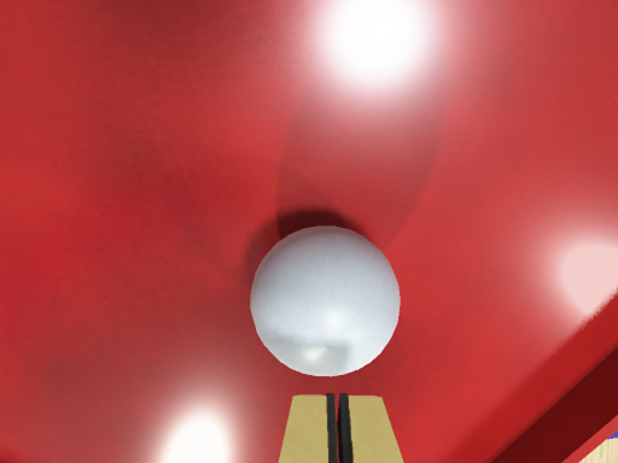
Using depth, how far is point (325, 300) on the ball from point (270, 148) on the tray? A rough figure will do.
2in
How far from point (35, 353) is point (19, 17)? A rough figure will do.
4in
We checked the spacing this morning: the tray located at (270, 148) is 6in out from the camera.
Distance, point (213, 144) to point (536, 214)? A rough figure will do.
4in
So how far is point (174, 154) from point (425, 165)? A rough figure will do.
3in
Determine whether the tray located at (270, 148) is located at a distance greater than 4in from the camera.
yes
